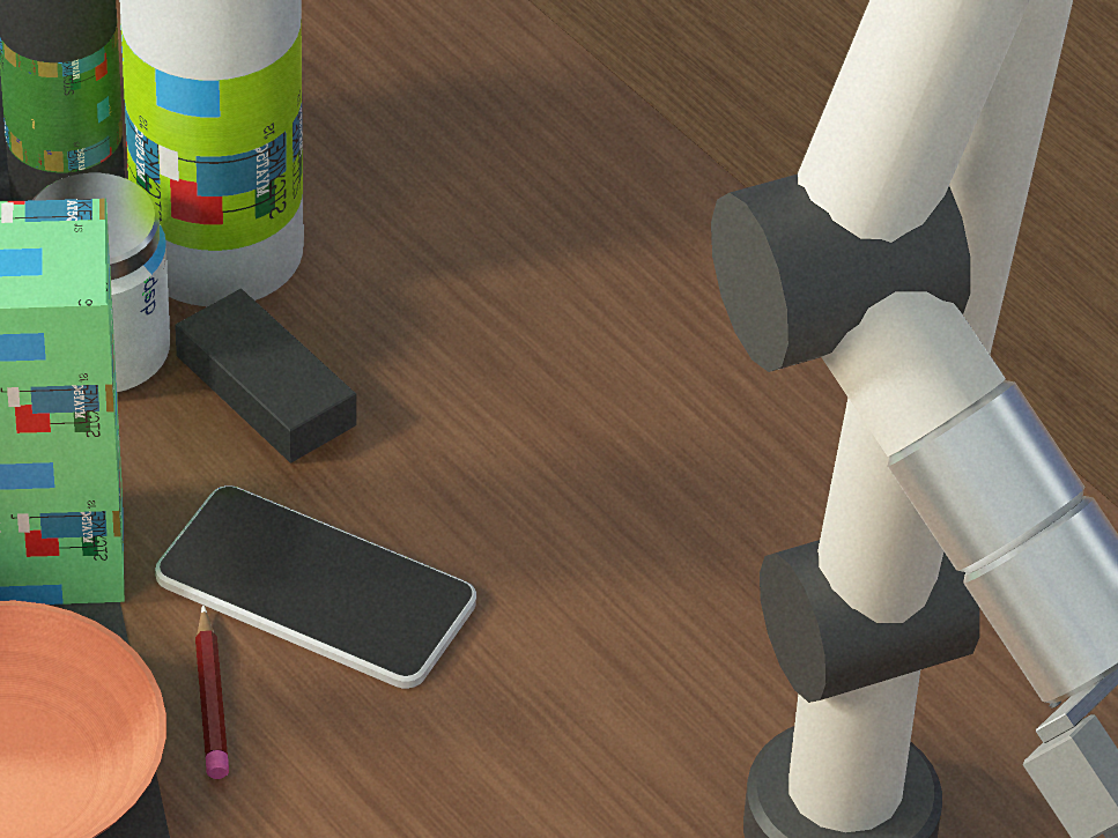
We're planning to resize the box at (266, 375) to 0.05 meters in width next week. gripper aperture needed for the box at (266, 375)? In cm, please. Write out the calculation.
Depth: about 223.1 cm
Edges: (234, 408), (297, 341)
Apparent size = sqrt((297 - 234)^2 + (408 - 341)^2) = 92 px
Focal length: about 4510 px
Real size = depth * apparent size / focal length = 223.1 * 92 / 4510 = 4.6 cm
